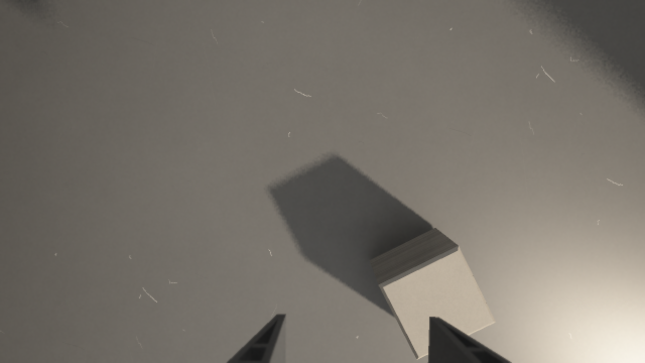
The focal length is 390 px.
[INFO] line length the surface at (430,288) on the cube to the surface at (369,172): 7 centimetres
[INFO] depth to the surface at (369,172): 21.9 centimetres
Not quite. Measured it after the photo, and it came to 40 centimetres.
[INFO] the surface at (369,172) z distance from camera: 40 centimetres
